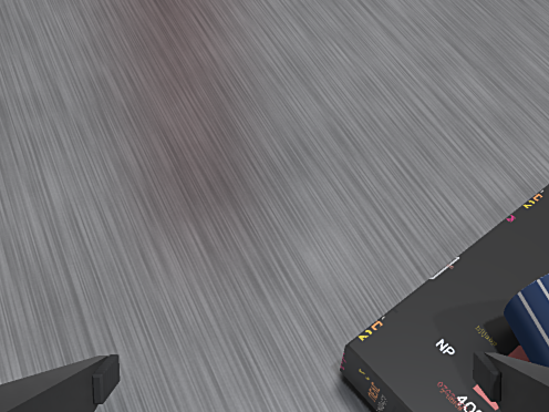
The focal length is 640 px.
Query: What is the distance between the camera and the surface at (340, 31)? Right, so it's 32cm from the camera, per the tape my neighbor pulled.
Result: 32cm.
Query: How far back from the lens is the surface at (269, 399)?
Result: 20.5cm.
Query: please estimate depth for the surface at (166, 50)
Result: 31cm.
